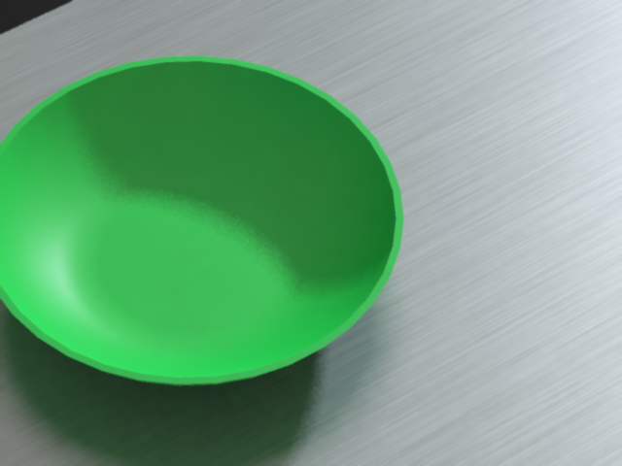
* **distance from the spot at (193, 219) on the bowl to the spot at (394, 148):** 9.1 cm.
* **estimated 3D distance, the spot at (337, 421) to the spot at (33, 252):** 13.7 cm.
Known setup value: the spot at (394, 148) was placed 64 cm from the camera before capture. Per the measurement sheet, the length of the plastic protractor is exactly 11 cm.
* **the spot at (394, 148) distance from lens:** 64 cm.
